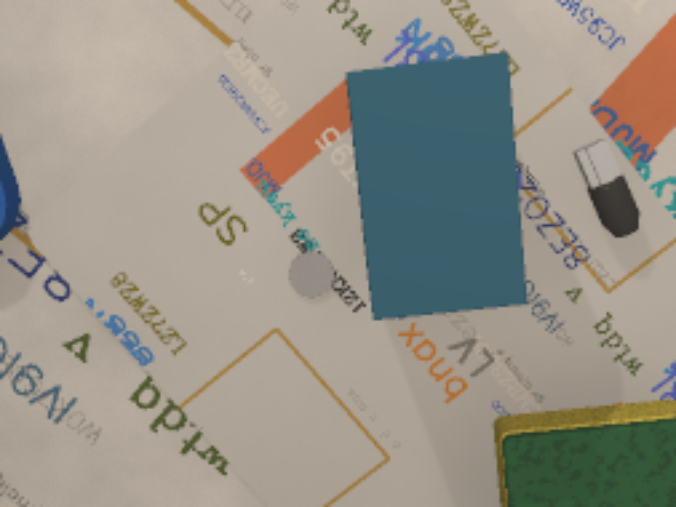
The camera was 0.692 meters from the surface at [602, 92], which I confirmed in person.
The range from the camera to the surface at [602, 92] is 0.692 meters.
